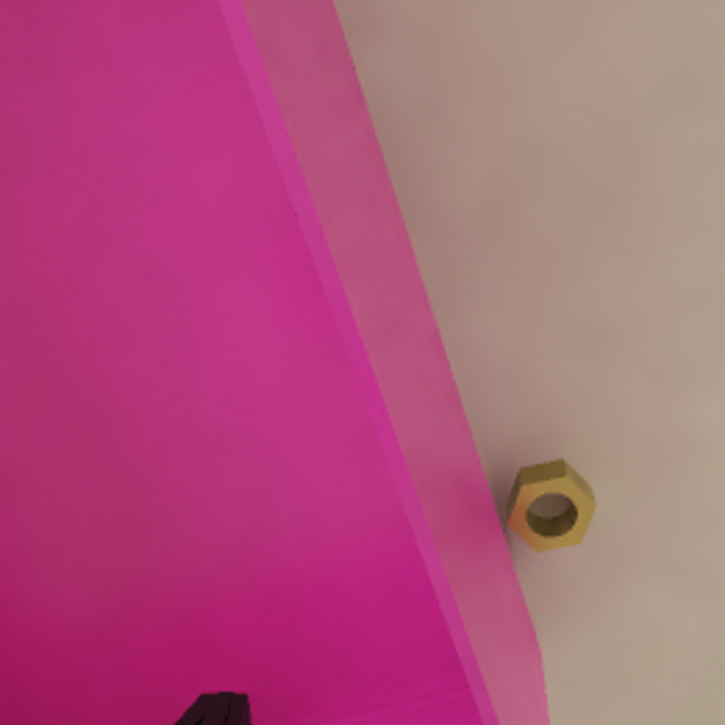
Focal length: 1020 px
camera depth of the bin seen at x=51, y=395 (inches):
8.3
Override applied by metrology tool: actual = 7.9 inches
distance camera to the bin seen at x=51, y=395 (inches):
7.9
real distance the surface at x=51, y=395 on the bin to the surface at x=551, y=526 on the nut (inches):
3.9
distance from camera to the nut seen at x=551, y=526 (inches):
7.9
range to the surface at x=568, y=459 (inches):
7.8
